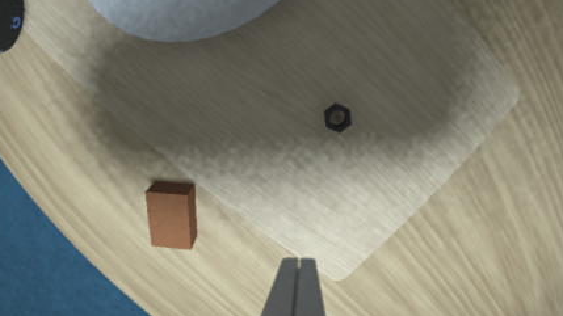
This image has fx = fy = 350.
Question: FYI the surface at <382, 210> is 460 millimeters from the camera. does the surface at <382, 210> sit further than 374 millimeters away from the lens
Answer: yes

